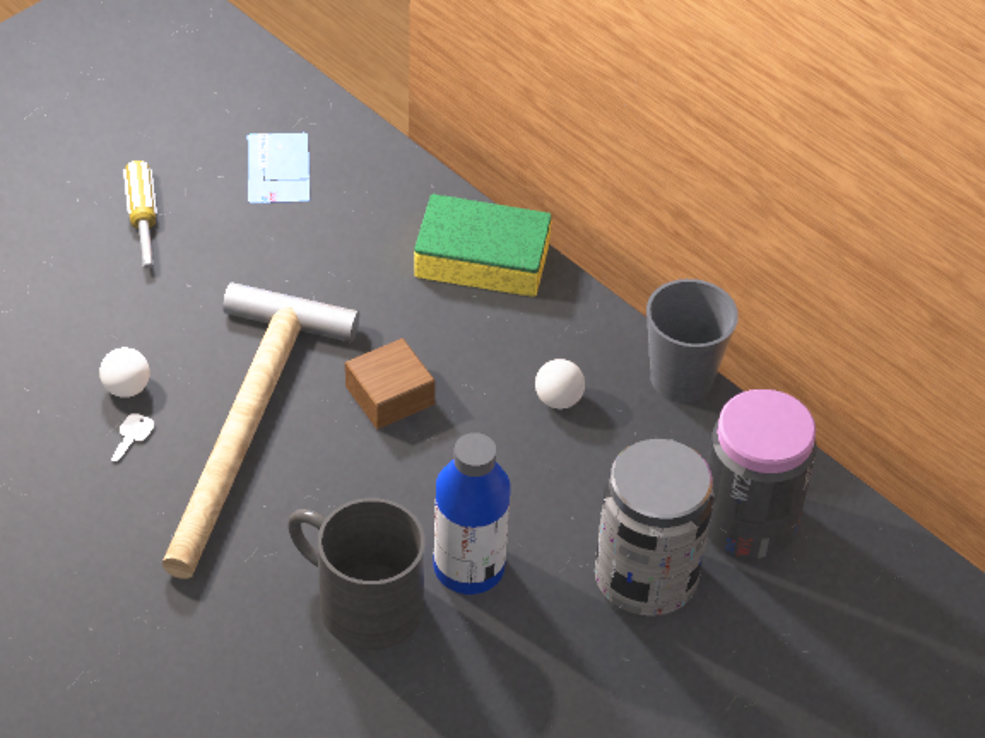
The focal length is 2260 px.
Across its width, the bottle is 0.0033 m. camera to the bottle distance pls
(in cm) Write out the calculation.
0.0033 m can't be right, so I'll go by the picture.
True size ≈ 5.2 cm
Edges: (435, 511), (506, 515)
Size in the image = sqrt((506 - 435)^2 + (515 - 511)^2) = 71 px
Depth = focal length * true size / size in the image = 2260 * 5.2 / 71 = 165.5 cm
